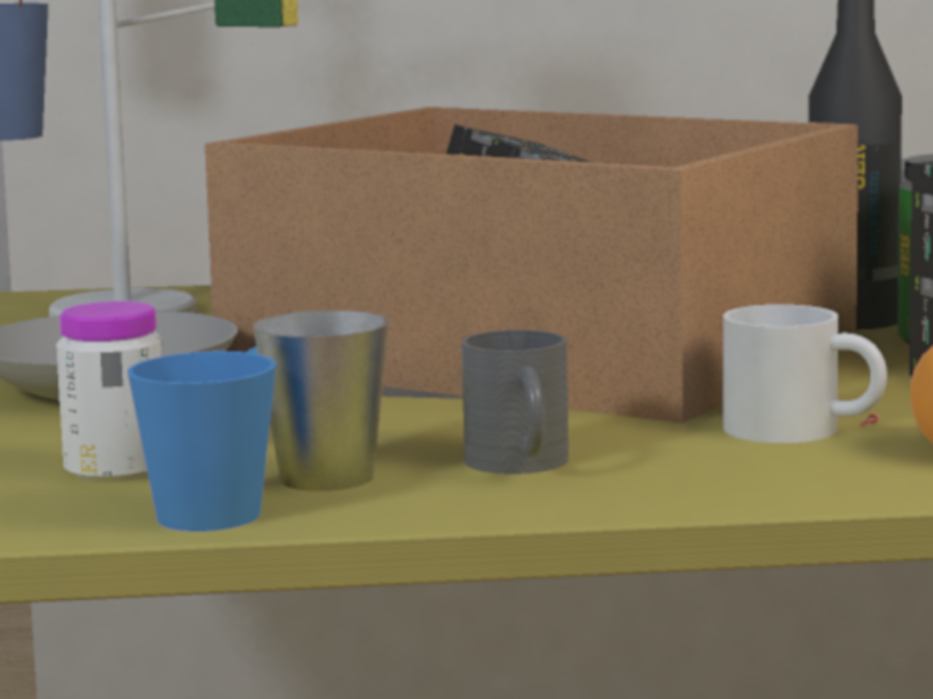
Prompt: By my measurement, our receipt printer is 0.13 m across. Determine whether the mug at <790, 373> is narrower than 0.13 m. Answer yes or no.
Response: Yes

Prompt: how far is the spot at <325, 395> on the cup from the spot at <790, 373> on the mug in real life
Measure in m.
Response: Approx. 0.3 m

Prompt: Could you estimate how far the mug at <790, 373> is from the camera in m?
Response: Approx. 1.34 m

